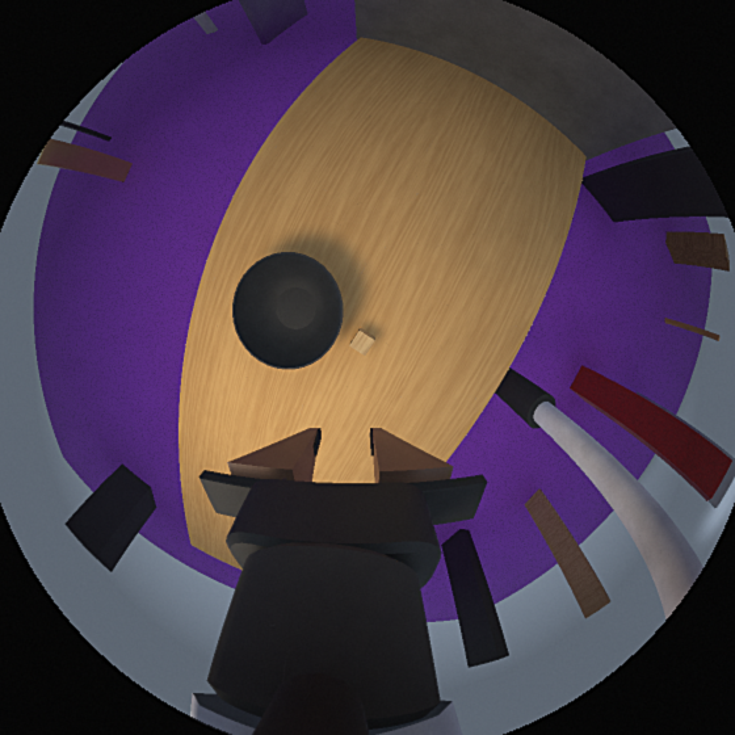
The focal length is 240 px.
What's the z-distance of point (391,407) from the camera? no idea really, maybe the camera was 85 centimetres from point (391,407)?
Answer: 47 centimetres
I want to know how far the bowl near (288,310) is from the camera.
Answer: 40 centimetres
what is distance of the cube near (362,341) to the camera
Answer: 39 centimetres
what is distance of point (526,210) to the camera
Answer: 34 centimetres
